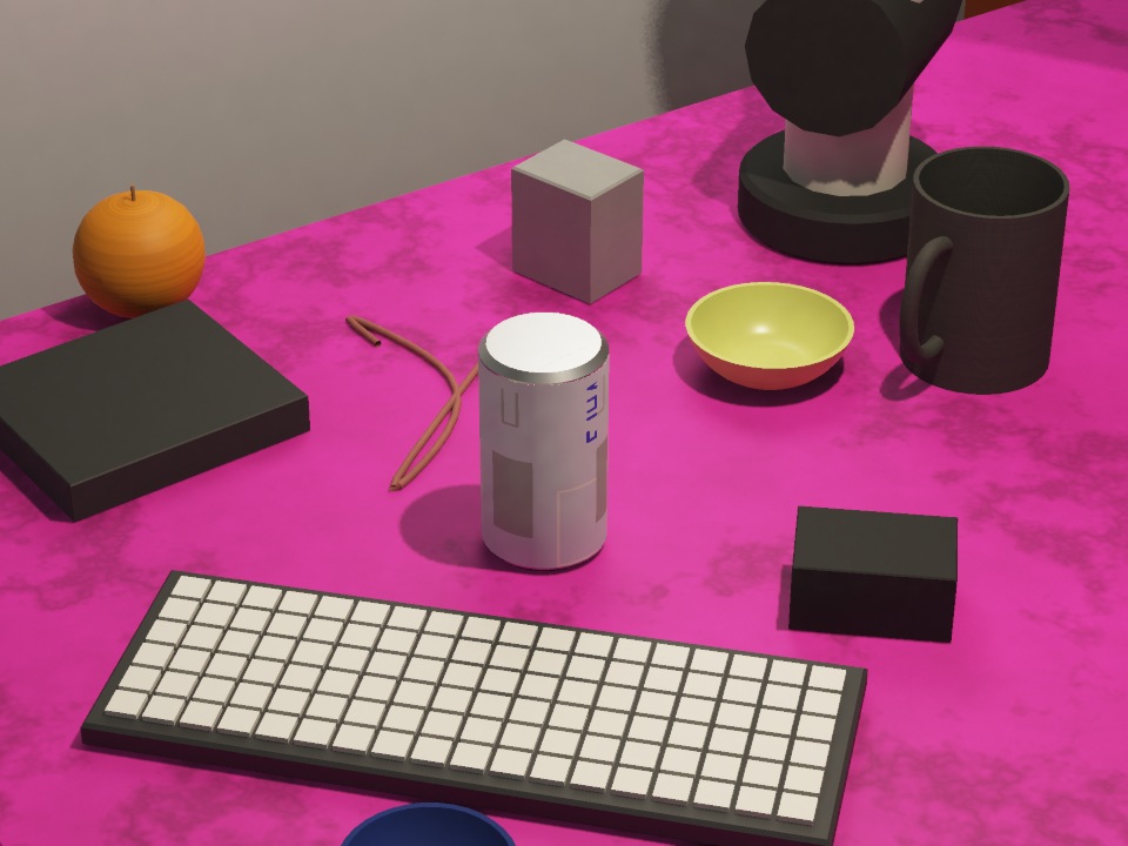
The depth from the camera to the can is 1.36 metres.
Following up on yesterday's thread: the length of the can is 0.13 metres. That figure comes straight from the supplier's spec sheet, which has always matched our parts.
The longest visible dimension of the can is 0.13 metres.
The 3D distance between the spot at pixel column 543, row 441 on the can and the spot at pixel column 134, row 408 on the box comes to 0.26 metres.
